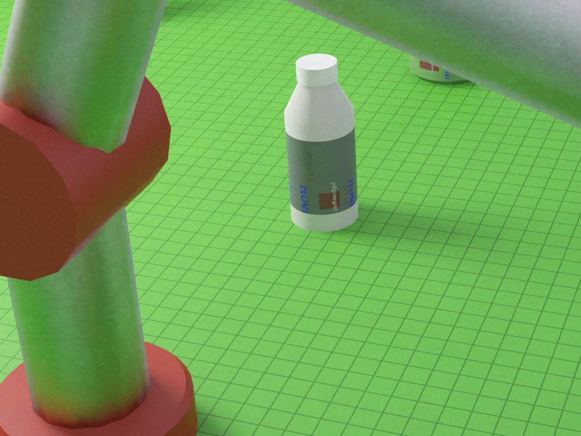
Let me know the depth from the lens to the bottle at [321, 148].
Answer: 96.6 cm
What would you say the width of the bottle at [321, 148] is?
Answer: 5.1 cm
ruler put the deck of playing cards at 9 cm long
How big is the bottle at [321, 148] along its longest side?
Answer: 13.4 cm
